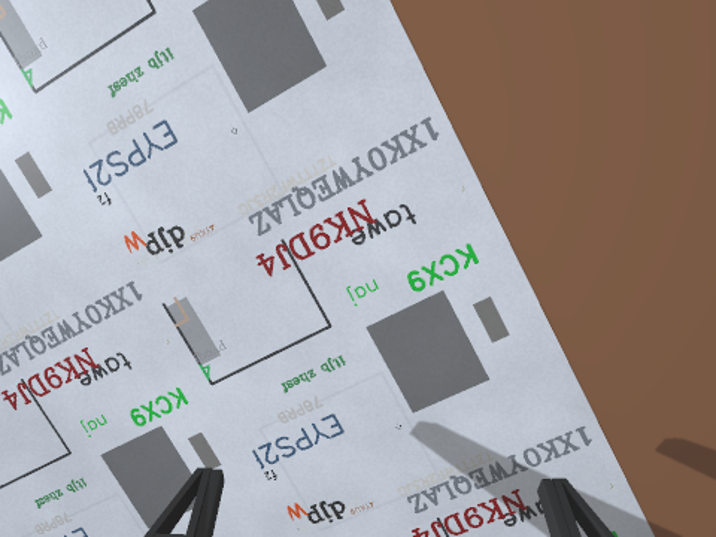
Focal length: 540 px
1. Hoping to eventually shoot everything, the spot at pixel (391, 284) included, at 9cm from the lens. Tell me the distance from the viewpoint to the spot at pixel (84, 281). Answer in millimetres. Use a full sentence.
The range from the camera to the spot at pixel (84, 281) is 150mm.
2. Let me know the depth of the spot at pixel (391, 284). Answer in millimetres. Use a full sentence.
The distance from the camera to the spot at pixel (391, 284) is 142mm.
